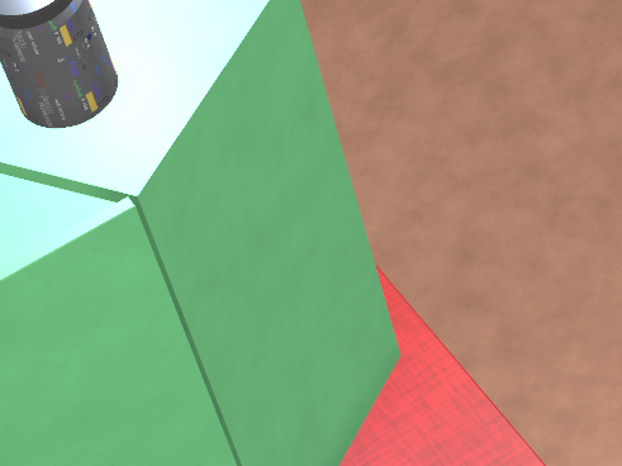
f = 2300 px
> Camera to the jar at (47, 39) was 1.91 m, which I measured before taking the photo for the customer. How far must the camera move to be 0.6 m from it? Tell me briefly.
It works out to 1.31 m.
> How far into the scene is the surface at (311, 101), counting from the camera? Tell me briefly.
2.16 m from the camera.
